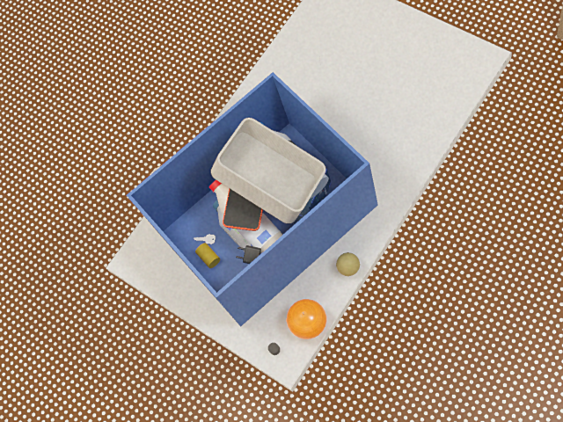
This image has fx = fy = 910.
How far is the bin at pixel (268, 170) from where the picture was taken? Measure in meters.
roughly 1.86 metres

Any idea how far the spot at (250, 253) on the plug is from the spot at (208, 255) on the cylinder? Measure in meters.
roughly 0.14 metres

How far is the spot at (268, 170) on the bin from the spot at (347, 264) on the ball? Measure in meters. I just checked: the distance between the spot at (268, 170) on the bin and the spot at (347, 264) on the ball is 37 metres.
That 37 metres doesn't fit this picture. I'd estimate 0.26 metres.

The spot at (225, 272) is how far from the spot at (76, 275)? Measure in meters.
roughly 1.12 metres

